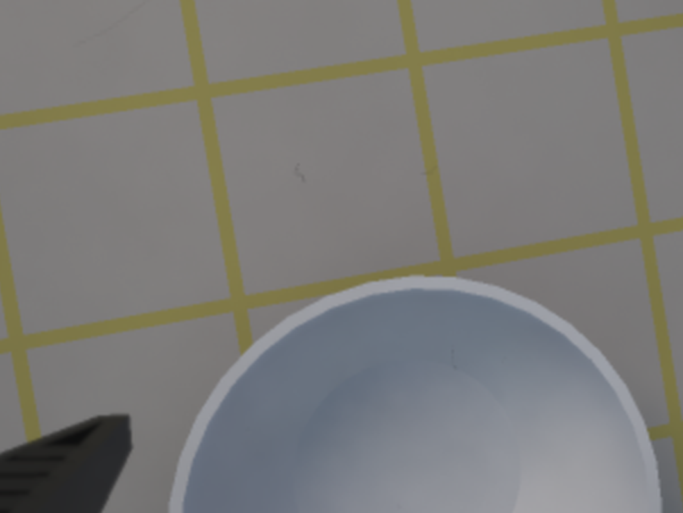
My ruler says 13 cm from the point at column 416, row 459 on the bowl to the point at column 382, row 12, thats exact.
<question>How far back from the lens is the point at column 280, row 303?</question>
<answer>24.7 cm</answer>
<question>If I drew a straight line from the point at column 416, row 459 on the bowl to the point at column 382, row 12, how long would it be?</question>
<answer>13 cm</answer>
